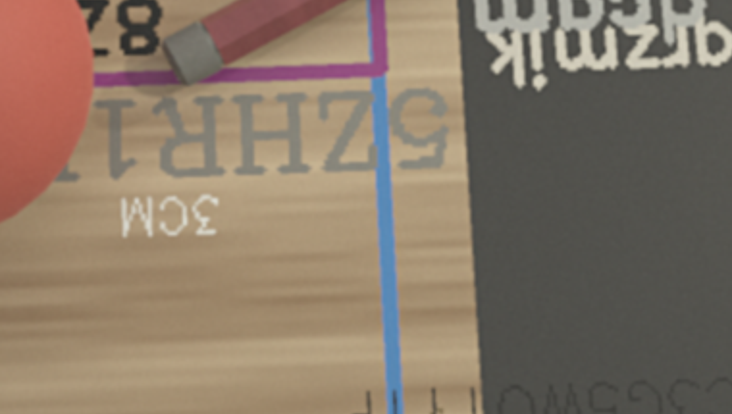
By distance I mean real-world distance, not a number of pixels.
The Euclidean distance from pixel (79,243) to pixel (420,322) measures 6 centimetres.
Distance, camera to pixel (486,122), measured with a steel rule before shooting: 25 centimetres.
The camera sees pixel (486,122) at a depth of 25 centimetres.
